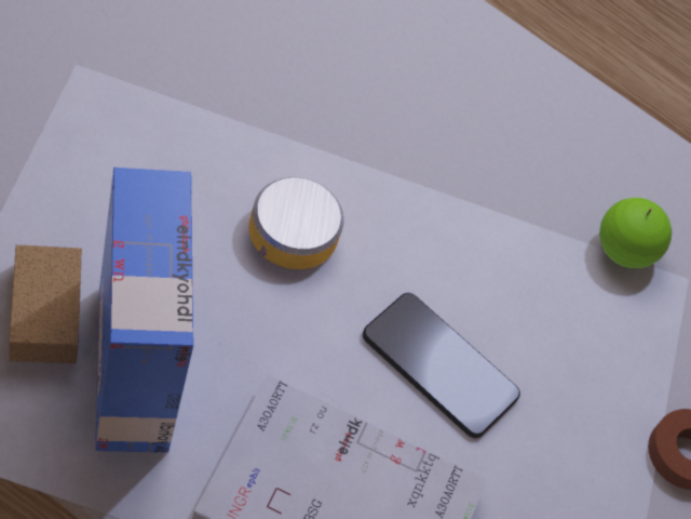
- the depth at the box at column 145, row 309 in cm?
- about 112.8 centimeters
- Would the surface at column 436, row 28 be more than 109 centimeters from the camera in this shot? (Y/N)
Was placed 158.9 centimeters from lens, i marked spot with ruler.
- Y
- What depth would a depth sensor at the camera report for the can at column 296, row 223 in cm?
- about 138.3 centimeters
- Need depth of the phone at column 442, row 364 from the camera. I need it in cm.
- about 136.6 centimeters
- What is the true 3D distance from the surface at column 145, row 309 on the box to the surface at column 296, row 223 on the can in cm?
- about 28.4 centimeters
